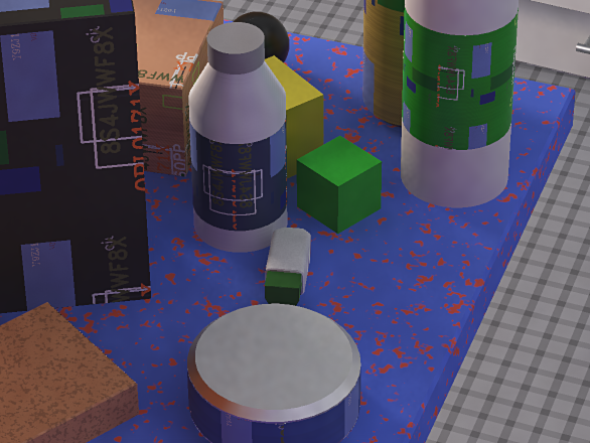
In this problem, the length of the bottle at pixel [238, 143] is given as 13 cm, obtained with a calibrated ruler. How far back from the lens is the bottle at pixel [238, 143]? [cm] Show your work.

True span = 13.0 cm (given)
Edges: (238, 22), (238, 252)
Span in pixels = 252 - 22 = 230 px
Focal length ≈ 2190 px
Depth = focal length × true span / span in pixels = 2190 × 13.0 / 230 = 123.8 cm
